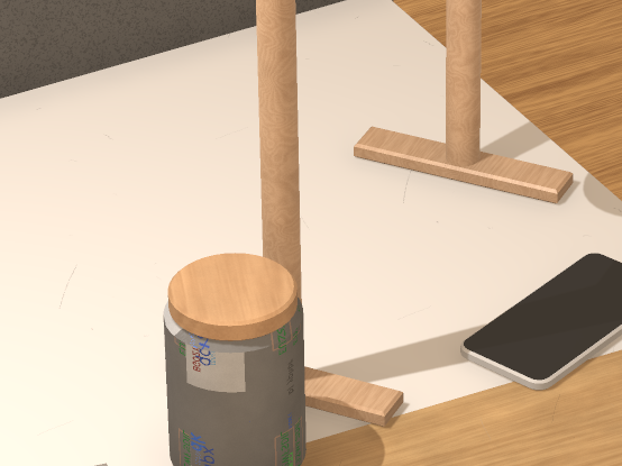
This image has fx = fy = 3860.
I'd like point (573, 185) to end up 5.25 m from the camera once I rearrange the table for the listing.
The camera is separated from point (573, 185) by 2.79 m.
